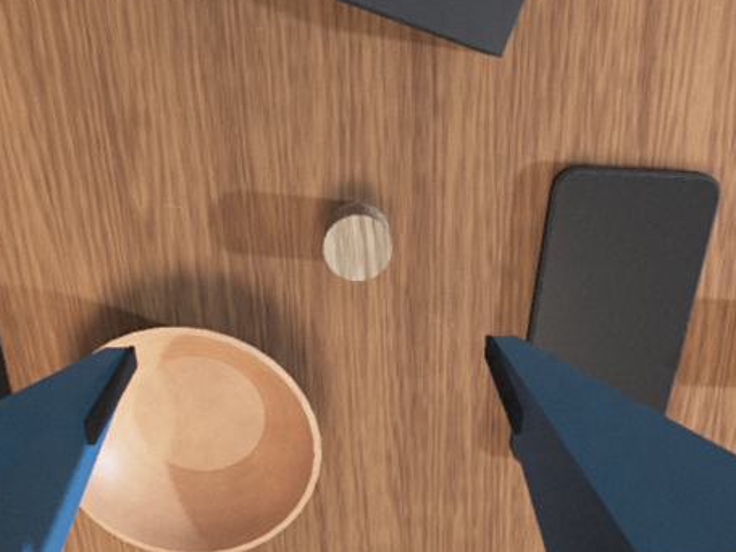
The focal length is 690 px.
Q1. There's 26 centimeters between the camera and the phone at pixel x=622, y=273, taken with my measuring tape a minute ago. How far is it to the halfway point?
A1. 13 centimeters

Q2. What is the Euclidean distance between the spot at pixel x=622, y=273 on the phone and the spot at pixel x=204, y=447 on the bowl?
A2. 17.9 centimeters

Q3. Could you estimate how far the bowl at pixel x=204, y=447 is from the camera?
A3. 28.4 centimeters

